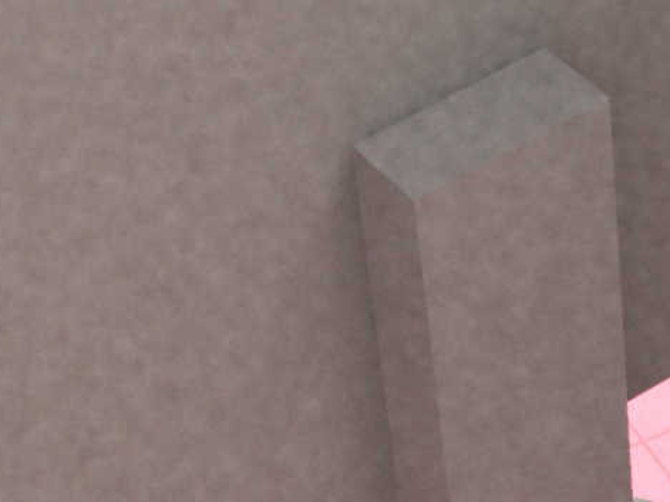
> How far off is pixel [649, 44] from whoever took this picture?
Around 0.738 m.
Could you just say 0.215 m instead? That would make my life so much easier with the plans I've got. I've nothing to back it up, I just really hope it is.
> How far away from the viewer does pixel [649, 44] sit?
Around 0.738 m.
